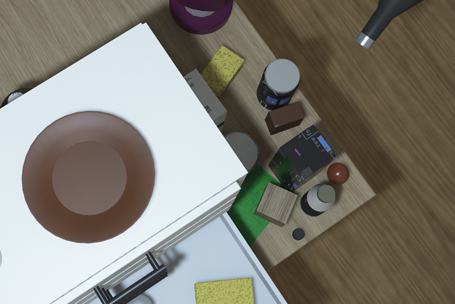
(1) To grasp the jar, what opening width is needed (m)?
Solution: Close to 0.07 m.
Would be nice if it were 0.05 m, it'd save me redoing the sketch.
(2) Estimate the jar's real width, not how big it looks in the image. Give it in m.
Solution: roughly 0.07 m
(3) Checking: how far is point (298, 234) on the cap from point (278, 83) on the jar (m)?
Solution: The distance is about 0.29 m.
